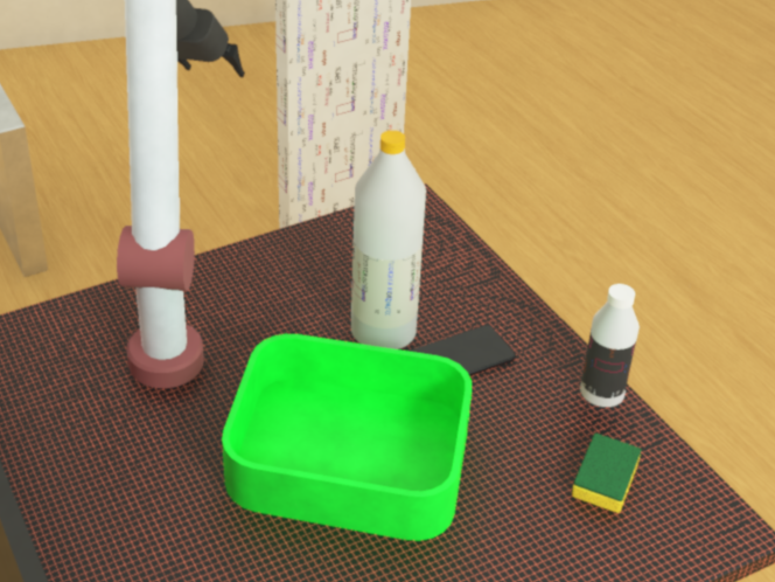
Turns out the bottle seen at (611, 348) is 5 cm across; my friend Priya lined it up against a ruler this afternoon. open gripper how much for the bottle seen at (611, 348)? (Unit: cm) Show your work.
Real size = 5.0 cm (your figure)
There's nothing to calculate: the width is 5.0 cm.
